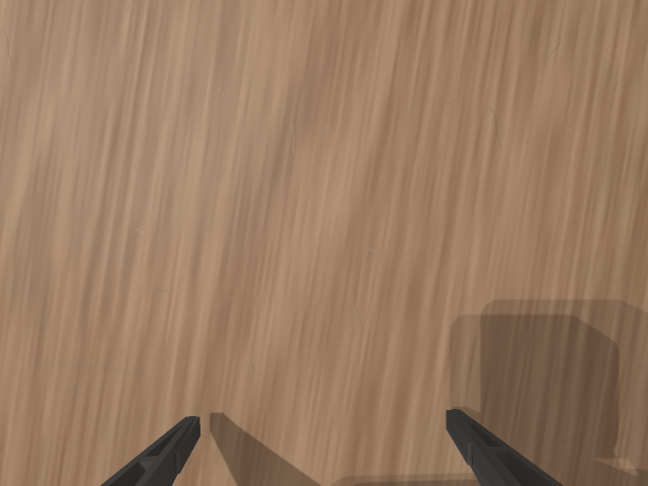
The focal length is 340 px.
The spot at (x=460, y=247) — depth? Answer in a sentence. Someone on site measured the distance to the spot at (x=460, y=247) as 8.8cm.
That's 8.8cm.
